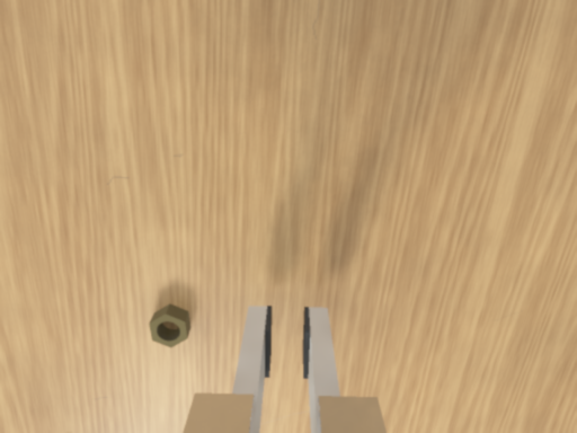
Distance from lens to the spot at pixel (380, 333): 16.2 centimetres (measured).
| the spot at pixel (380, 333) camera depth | 16.2 centimetres |
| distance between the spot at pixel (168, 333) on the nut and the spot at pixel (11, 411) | 8.3 centimetres |
